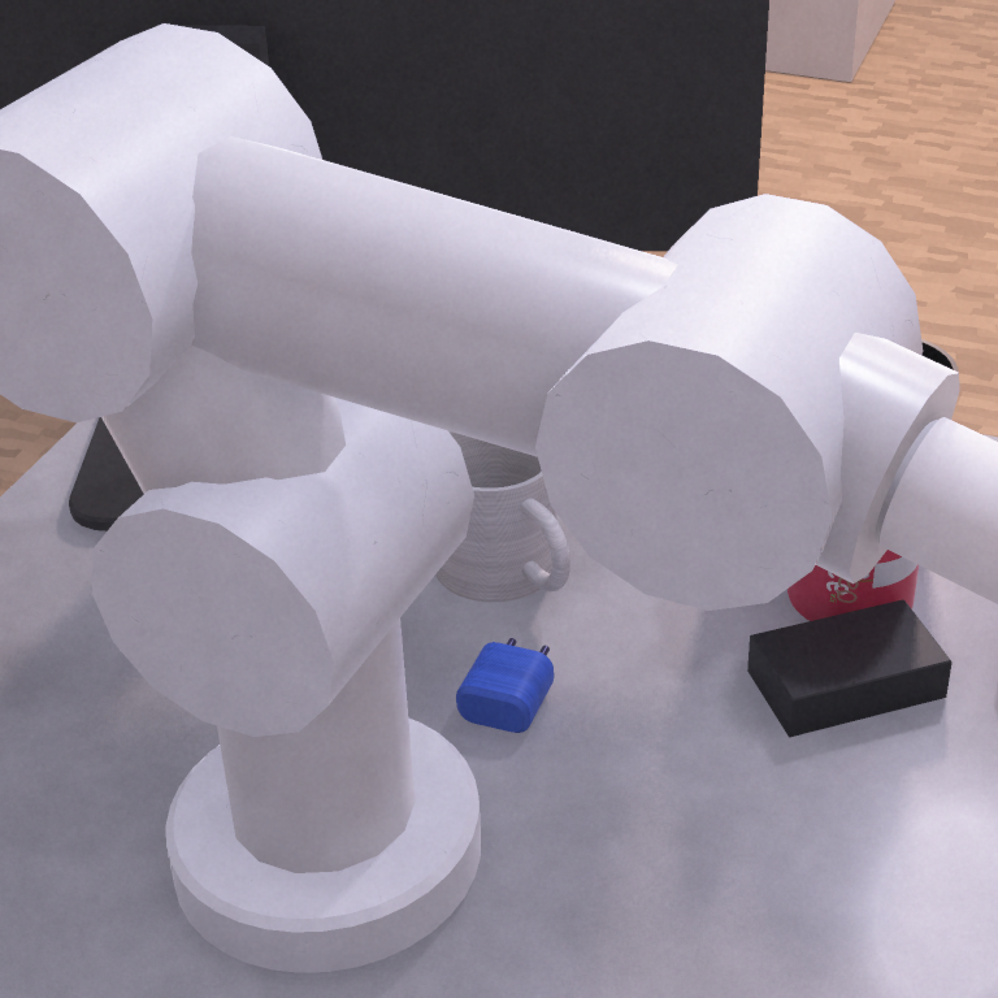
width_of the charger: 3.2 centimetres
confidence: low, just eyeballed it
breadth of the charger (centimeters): 4
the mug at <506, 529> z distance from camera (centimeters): 97.4
